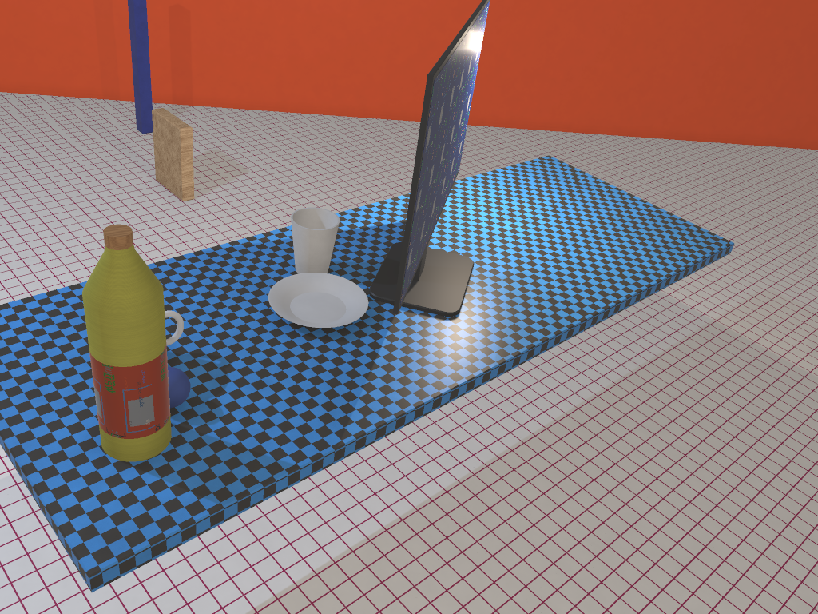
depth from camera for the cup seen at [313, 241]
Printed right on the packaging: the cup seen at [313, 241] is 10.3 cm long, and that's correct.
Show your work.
True size = 10.3 cm (as stated)
Endpoints: (315, 208), (315, 272)
Apparent size = 272 - 208 = 64 px
Focal length ~ 750 px
Depth = focal length * true size / apparent size = 750 * 10.3 / 64 = 120.7 cm
